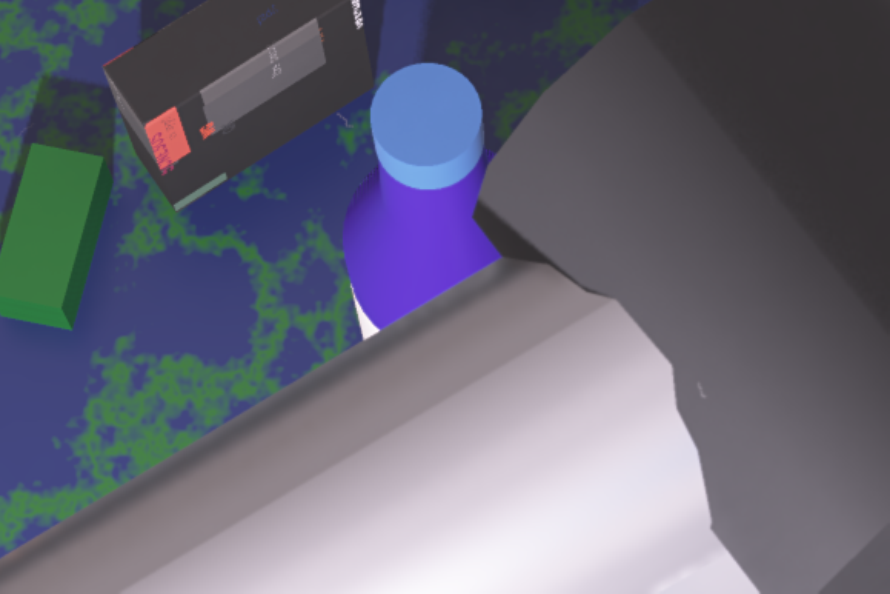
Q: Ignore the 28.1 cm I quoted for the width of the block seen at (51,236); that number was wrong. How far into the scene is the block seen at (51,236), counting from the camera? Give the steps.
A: True size ≈ 3.0 cm
Edge pixels: (9, 224), (94, 248)
Size in pixels = √((94 - 9)² + (248 - 224)²) = 88 px
Focal length ≈ 3120 px
Distance = focal length · true size / size in pixels = 3120 · 3.0 / 88 = 106.4 cm
